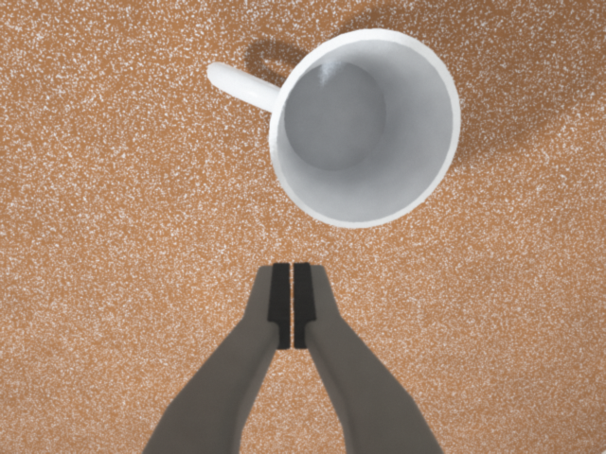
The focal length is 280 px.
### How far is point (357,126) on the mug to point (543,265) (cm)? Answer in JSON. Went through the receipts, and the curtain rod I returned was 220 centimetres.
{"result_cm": 22.5}

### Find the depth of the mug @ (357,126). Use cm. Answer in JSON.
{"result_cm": 19.9}

